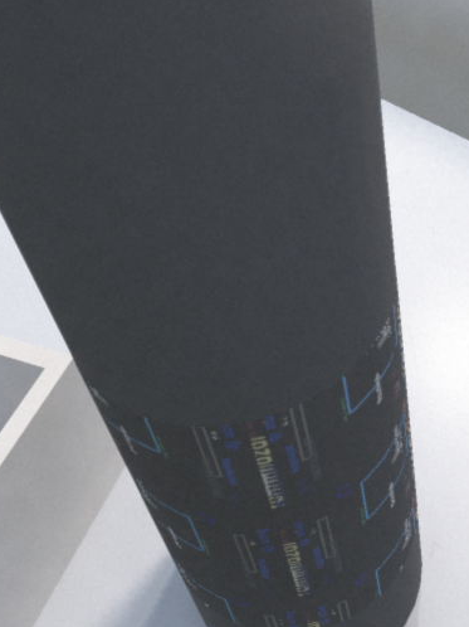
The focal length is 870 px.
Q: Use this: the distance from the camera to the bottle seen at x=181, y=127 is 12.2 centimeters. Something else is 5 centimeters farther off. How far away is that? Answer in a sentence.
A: Going by the figure you gave, it's 17.2 centimeters.
